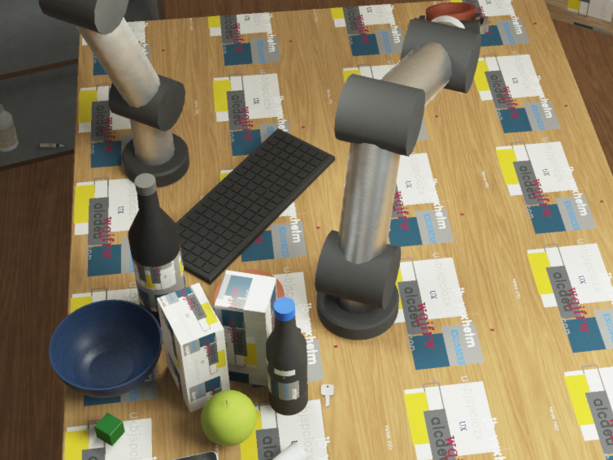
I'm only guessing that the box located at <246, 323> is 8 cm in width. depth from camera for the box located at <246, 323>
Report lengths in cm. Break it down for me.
Physical size ≈ 7.3 cm
Edge pixels: (222, 325), (271, 331)
Size in pixels = √((271 - 222)² + (331 - 325)²) = 49 px
Focal length ≈ 1230 px
Distance = focal length × physical size / size in pixels = 1230 × 7.3 / 49 = 183.2 cm
